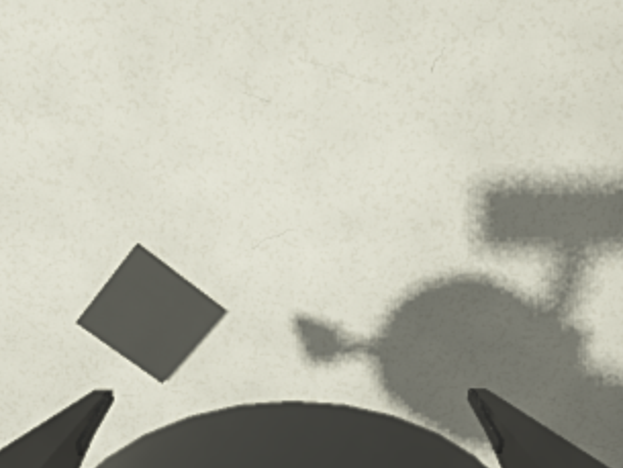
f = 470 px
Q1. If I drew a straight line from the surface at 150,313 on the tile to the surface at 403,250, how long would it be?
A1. 14 cm

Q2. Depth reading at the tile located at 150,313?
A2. 26 cm

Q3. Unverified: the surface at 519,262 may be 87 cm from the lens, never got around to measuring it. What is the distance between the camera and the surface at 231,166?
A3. 24 cm

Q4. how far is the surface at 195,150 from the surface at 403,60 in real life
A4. 11 cm

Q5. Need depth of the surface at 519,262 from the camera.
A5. 25 cm

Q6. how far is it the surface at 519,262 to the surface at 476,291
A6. 3 cm

